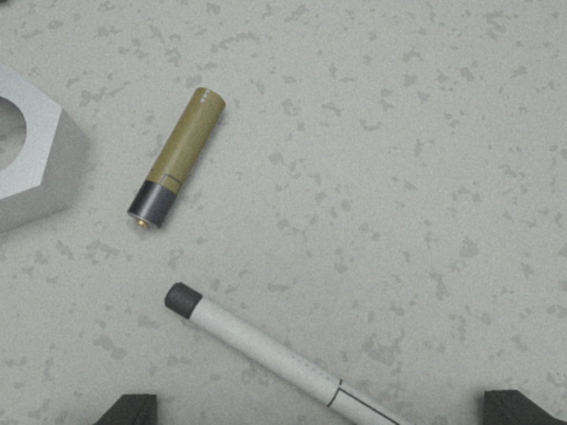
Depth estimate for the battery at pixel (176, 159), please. 129 millimetres
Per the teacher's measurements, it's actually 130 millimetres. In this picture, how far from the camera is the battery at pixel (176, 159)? 130 millimetres
